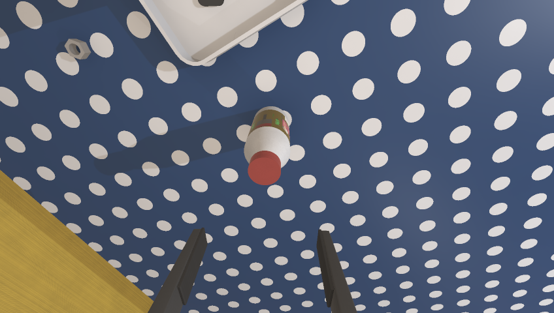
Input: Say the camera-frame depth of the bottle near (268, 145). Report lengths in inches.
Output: about 8.4 inches
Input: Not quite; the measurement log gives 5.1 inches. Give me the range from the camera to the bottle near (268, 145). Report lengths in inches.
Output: 5.1 inches
